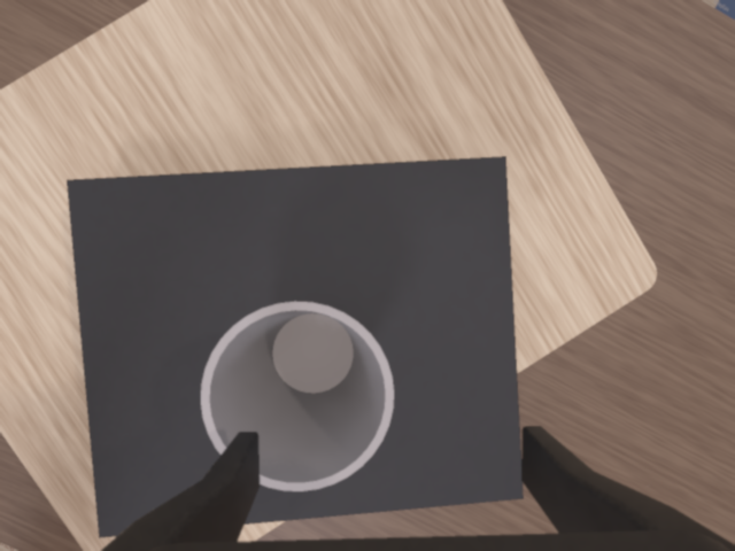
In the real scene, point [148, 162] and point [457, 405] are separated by 22.7 cm, point to point.
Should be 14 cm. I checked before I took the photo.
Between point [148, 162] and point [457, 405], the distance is 14 cm.
